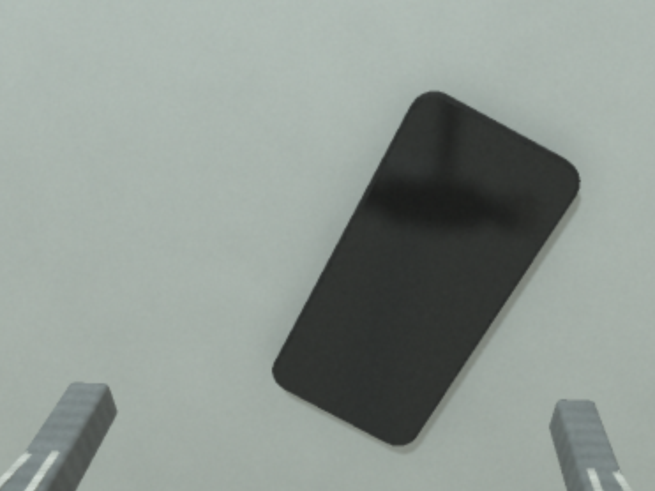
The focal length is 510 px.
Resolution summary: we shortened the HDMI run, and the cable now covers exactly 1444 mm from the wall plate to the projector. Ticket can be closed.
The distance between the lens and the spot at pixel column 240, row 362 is 242 mm.
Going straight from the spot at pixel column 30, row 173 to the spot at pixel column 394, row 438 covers 190 mm.
